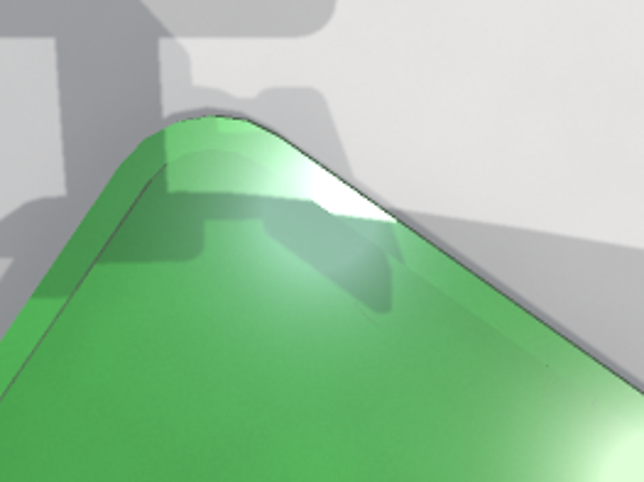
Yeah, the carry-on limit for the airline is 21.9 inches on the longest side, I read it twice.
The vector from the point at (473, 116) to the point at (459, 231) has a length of 0.9 inches.
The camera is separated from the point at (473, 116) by 9.2 inches.
